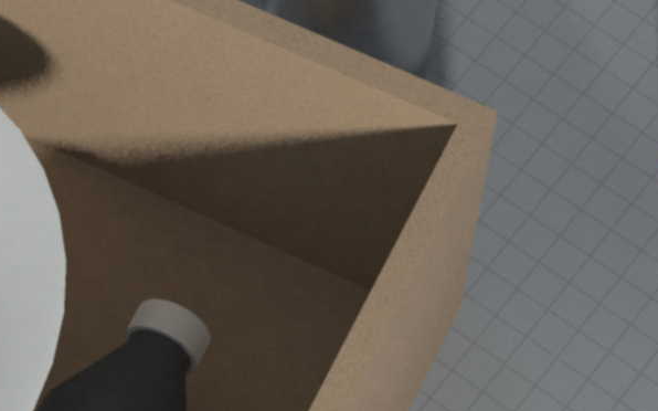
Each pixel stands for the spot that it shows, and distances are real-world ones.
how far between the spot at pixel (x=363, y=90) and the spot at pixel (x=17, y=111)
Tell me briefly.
Roughly 0.207 m in a straight line.
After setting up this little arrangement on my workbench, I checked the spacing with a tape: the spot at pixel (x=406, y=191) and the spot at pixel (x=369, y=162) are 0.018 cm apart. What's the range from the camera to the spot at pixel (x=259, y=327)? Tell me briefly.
Around 1.016 m.
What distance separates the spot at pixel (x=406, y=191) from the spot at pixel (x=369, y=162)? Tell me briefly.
0.018 cm can't be right. It looks like about 0.018 m.
